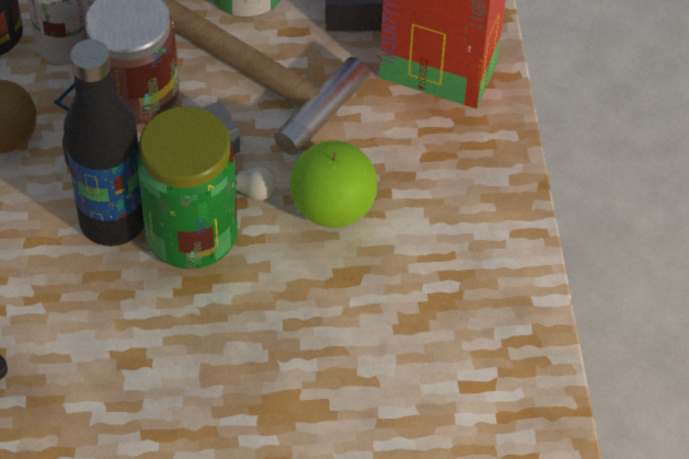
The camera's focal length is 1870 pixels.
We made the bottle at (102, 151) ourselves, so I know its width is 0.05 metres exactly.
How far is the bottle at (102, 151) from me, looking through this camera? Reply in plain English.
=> The depth is 1.31 metres.
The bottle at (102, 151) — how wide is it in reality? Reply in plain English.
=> The stated value is 0.05 metres.
